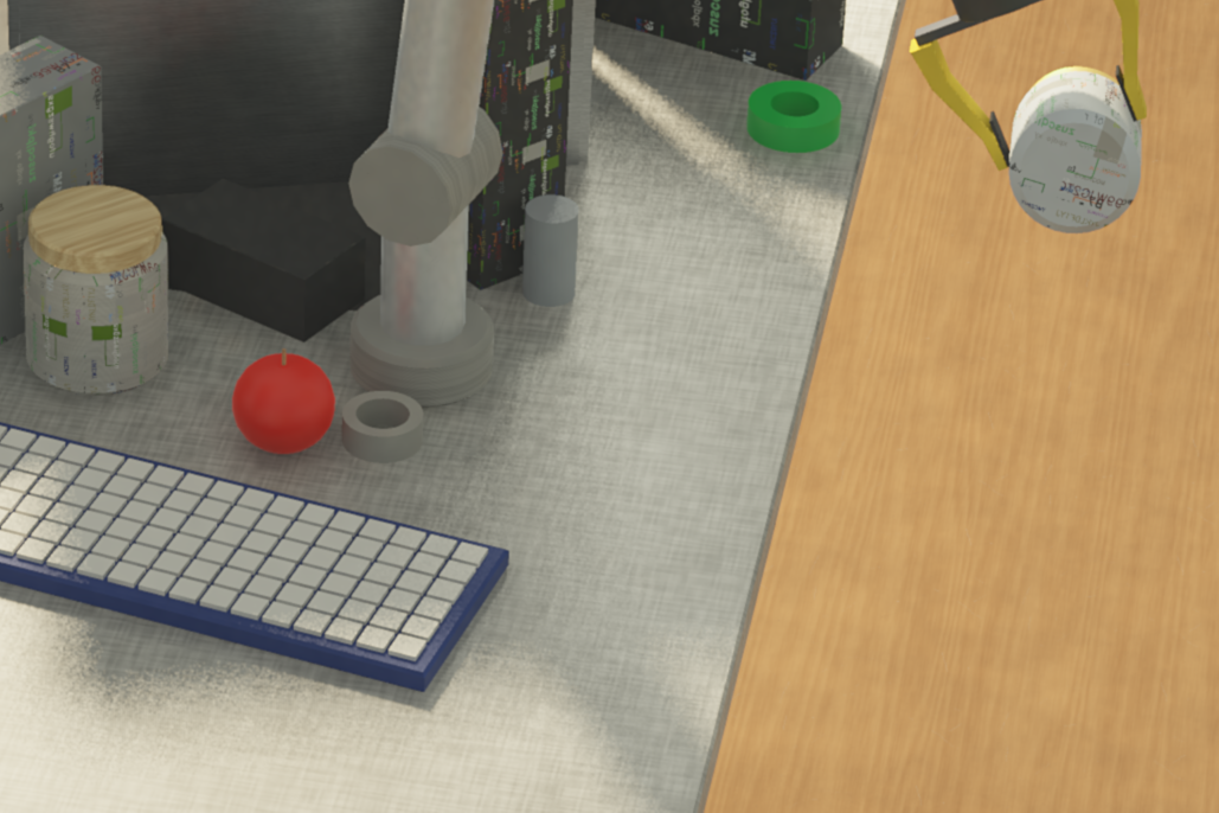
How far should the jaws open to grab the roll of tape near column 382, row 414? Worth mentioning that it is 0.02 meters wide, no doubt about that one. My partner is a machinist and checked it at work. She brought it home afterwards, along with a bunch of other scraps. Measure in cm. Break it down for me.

Actual span ≈ 2.0 cm (as stated)
There's nothing to calculate: the width is 2.0 cm.
